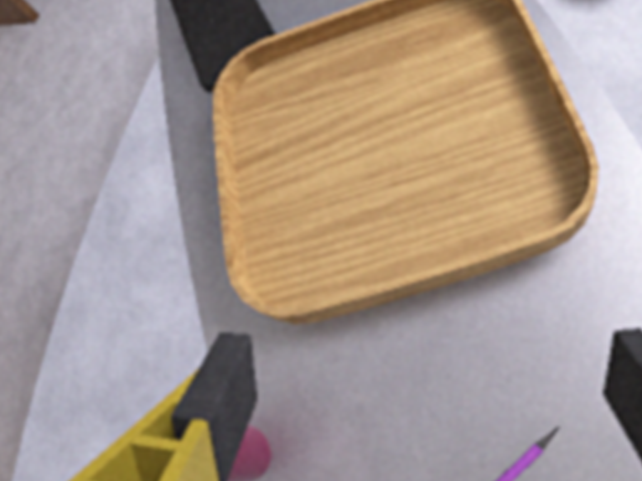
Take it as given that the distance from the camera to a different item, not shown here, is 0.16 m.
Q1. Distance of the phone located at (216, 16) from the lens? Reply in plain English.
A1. Somewhere near 0.469 m.

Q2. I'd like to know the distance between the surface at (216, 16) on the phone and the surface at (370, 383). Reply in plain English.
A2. Approximately 0.329 m.

